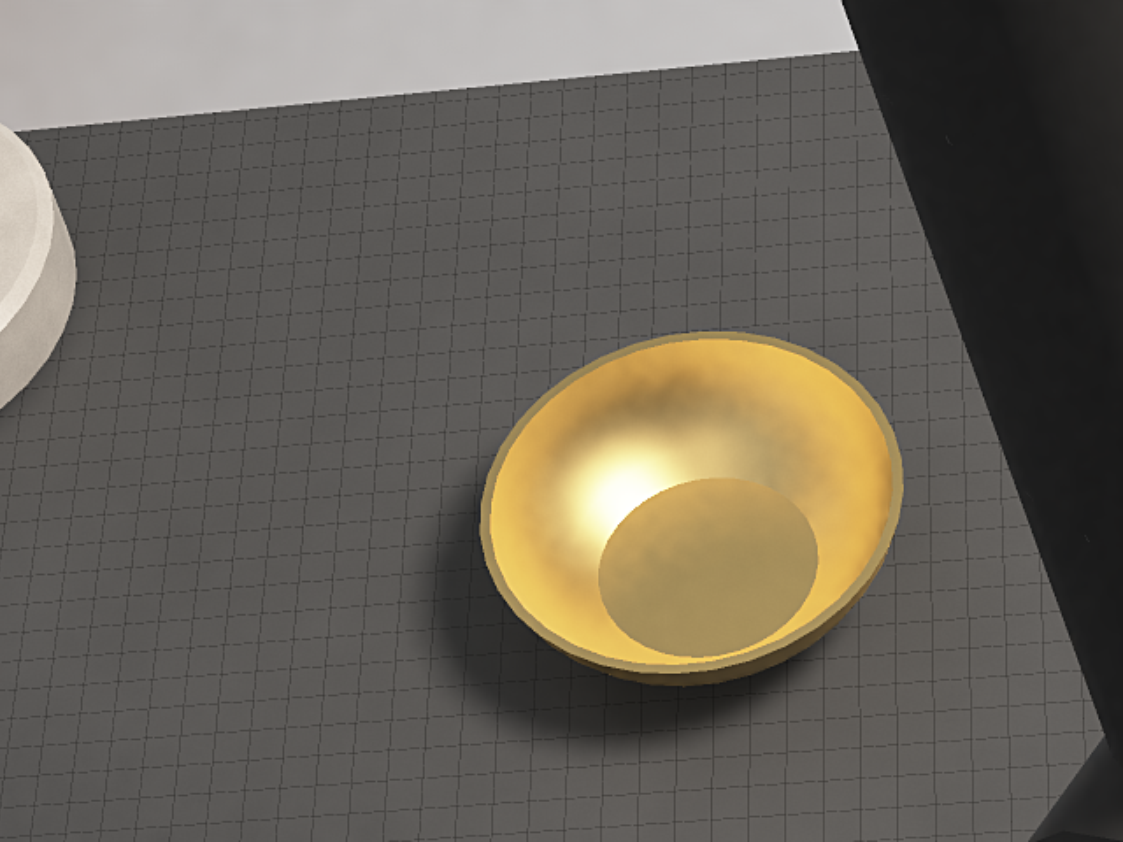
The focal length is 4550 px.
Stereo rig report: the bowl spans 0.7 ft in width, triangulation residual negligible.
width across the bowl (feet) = 0.7
